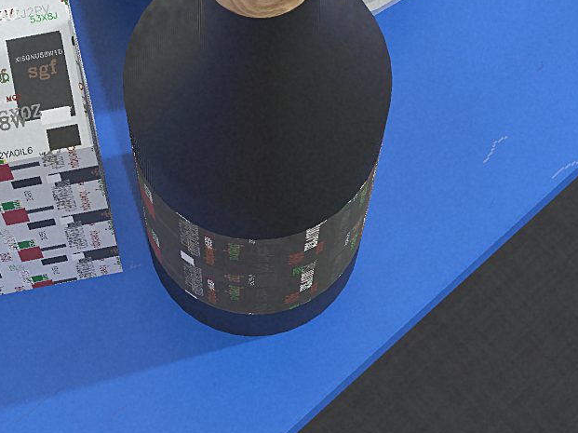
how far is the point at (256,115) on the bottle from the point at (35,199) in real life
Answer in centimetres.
12.2
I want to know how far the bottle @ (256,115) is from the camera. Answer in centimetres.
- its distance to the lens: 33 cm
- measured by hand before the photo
33
